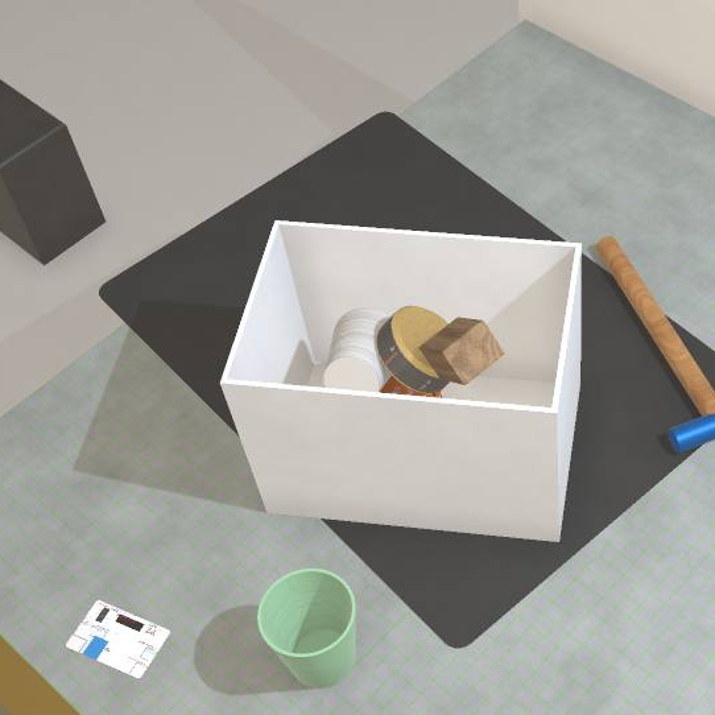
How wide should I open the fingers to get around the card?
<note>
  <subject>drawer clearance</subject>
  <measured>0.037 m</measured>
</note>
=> 0.05 m.
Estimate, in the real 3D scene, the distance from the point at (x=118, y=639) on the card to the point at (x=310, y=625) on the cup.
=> 0.19 m.
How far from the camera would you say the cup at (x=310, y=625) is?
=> 1.23 m.
